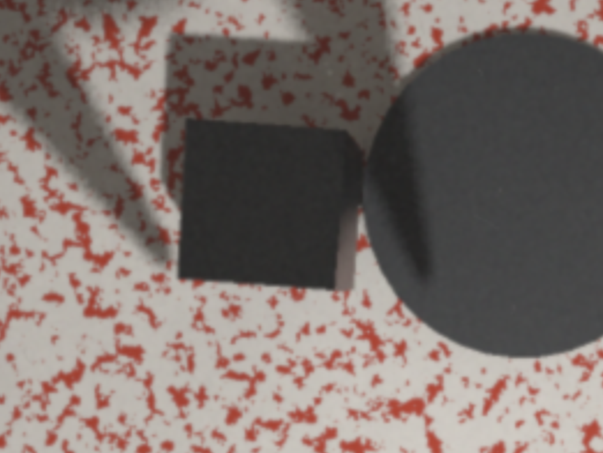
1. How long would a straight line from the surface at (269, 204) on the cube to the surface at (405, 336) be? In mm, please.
64
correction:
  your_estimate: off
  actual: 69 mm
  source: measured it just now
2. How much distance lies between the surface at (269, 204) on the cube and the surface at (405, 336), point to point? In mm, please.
69
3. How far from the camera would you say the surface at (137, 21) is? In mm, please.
316
